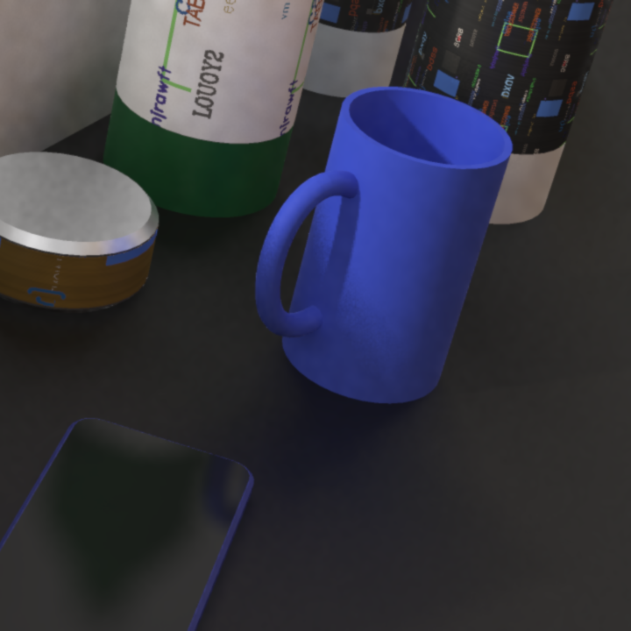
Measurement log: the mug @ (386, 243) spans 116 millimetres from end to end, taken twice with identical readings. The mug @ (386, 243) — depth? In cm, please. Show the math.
Real size = 11.6 cm (given)
Opposite edges: (327, 388), (421, 90)
Apparent size = sqrt((421 - 327)^2 + (388 - 90)^2) = 312 px
Focal length: about 1750 px
Depth = focal length * real size / apparent size = 1750 * 11.6 / 312 = 65.1 cm
